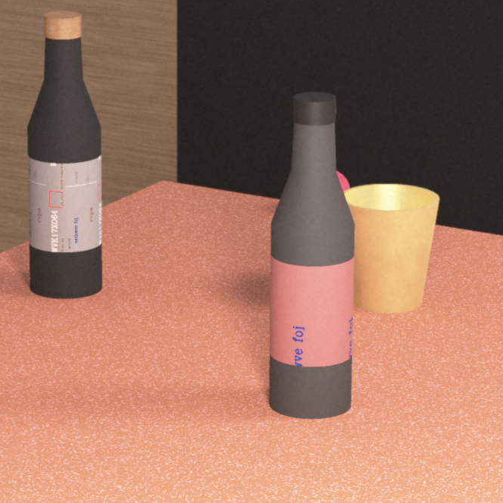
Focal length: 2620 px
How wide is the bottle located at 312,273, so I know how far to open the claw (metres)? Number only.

0.06

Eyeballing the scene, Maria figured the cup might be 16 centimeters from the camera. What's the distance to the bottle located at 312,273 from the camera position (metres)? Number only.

1.85

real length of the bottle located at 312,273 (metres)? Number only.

0.24

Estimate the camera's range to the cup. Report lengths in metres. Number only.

2.09

